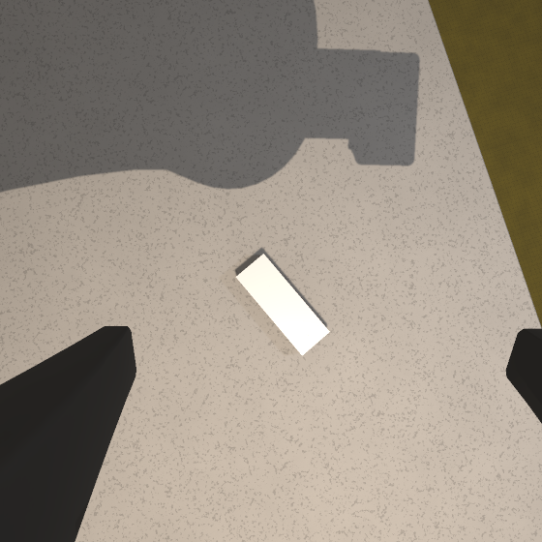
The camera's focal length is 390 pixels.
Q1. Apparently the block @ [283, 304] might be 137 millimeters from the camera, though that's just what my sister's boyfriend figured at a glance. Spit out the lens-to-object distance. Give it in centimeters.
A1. 34.4

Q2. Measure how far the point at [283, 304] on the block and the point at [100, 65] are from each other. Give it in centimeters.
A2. 28.4

